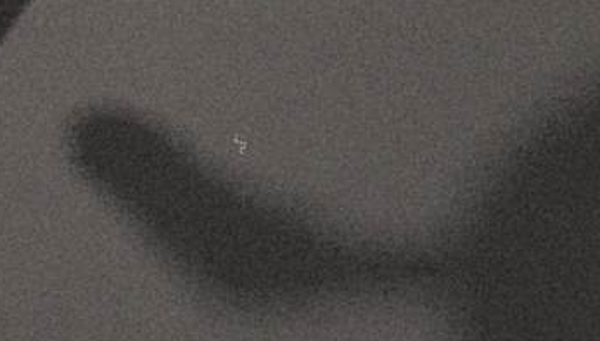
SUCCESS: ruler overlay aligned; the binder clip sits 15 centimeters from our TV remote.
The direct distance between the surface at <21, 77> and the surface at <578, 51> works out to 10.2 centimeters.
